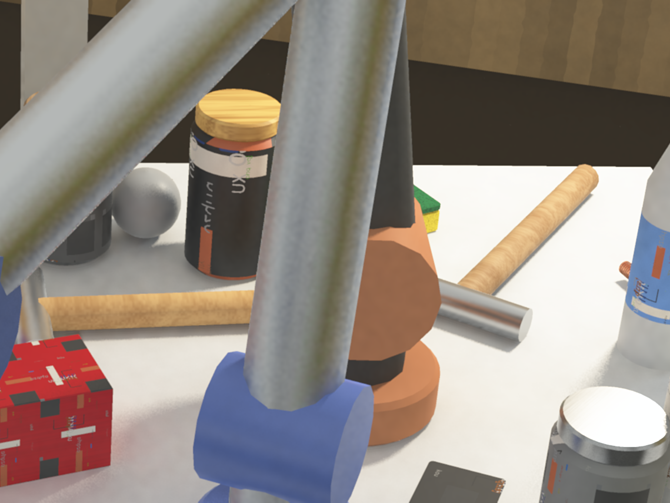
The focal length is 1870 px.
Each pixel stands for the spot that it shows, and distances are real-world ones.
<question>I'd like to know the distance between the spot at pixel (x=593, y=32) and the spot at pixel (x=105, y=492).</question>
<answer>2629 mm.</answer>
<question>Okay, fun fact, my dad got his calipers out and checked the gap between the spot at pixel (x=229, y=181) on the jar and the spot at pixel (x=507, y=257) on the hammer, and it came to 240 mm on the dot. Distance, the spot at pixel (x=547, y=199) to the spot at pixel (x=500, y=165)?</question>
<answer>1847 mm.</answer>
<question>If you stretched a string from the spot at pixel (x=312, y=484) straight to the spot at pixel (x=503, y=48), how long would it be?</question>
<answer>2787 mm.</answer>
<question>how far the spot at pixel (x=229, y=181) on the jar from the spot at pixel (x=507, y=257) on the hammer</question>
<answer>240 mm.</answer>
